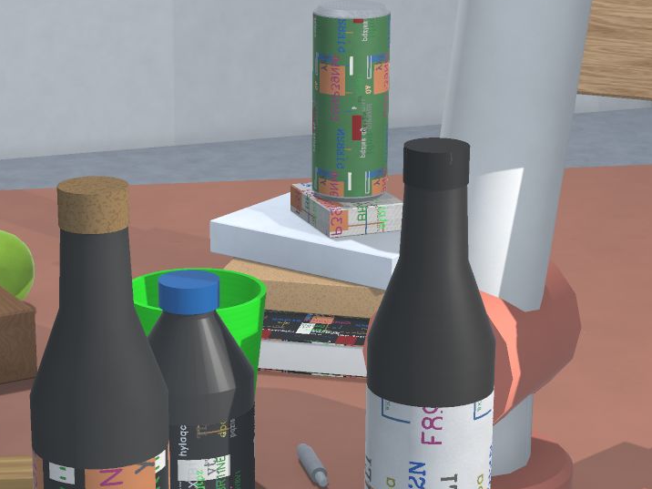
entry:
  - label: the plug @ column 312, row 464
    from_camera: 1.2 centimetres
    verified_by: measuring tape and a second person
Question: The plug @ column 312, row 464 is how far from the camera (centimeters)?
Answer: I think there's been a mix-up: it looks like 103.5 centimetres, not 1.2 centimetres.

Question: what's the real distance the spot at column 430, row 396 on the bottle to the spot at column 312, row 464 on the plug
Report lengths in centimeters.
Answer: 21.6 centimetres

